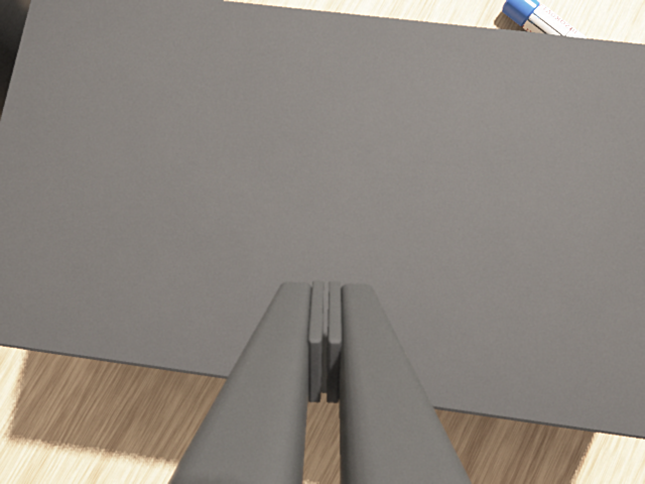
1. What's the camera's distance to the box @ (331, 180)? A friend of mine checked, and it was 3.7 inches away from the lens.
3.7 inches
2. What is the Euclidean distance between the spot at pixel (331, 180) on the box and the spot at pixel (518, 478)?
Approximately 4.5 inches
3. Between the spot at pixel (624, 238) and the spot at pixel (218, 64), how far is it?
Approximately 3.7 inches
